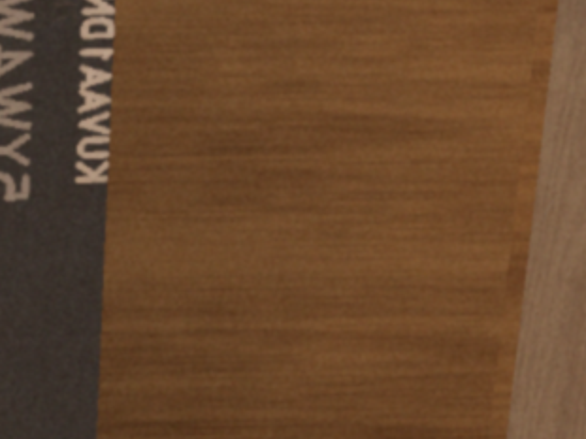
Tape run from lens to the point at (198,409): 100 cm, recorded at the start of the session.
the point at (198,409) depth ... 100 cm
